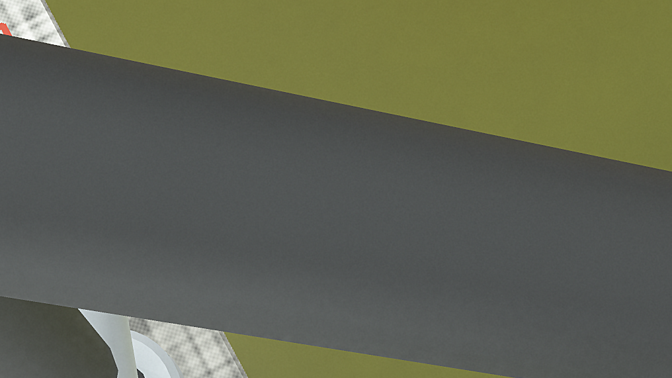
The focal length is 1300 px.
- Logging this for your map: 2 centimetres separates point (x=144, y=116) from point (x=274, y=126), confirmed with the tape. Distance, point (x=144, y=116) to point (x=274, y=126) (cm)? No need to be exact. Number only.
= 2
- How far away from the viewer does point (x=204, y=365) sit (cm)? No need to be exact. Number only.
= 63
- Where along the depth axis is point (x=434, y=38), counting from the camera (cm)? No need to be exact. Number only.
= 148
